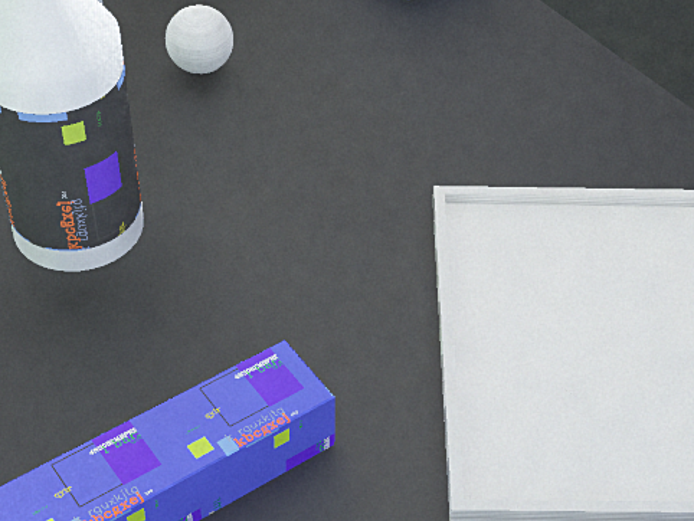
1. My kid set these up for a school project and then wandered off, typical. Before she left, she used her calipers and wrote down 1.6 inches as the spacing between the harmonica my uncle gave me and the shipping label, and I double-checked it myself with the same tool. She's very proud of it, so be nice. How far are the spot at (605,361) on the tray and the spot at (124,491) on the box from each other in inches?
~9.6 inches
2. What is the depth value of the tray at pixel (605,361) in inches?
~26.8 inches
